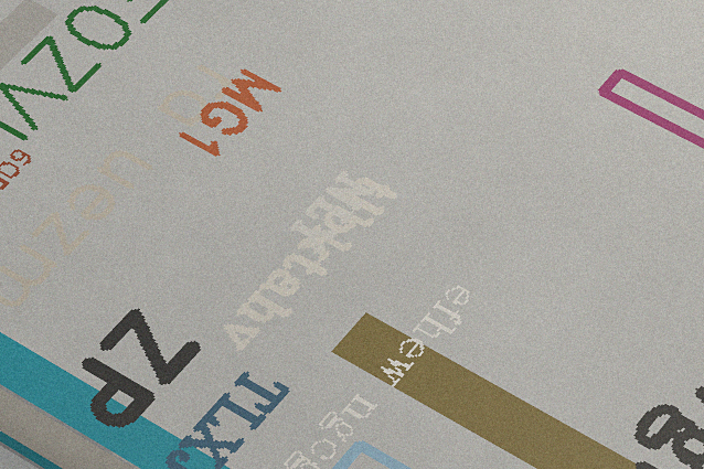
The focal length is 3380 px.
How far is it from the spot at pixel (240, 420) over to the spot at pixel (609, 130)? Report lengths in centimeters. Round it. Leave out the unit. 8
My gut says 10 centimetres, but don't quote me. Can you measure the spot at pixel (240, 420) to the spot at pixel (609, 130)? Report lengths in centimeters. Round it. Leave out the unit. 8
